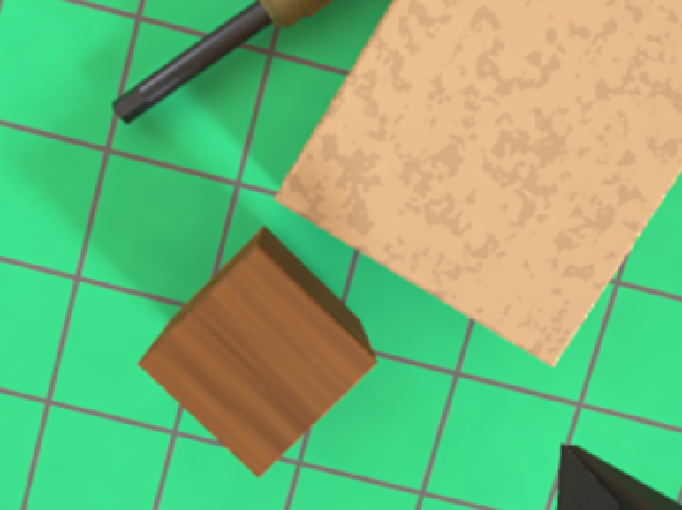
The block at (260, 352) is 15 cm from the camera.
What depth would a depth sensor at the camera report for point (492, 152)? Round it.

14 cm from the camera.

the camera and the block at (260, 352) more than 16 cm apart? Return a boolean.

False

